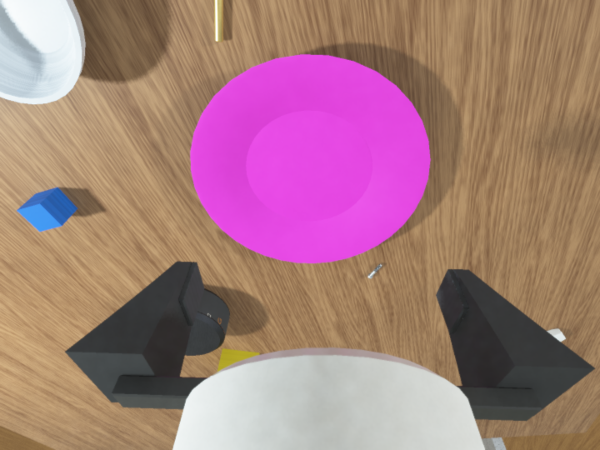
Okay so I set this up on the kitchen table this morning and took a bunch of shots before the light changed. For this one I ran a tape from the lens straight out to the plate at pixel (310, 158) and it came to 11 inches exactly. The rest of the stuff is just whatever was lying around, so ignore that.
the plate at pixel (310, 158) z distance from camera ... 11 inches
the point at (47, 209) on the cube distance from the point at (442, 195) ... 14.3 inches
